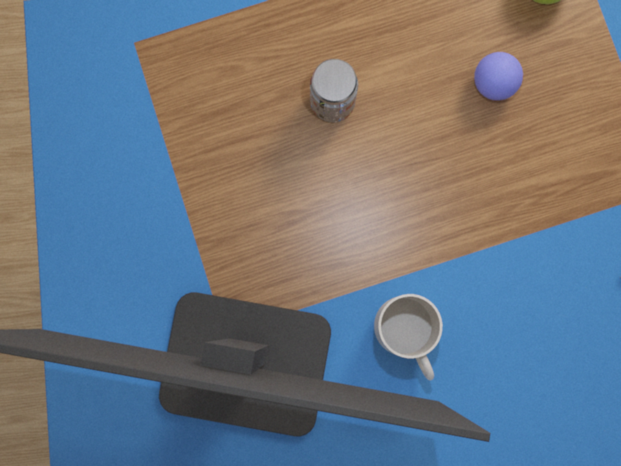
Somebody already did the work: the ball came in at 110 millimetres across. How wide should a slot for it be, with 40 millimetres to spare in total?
150 millimetres

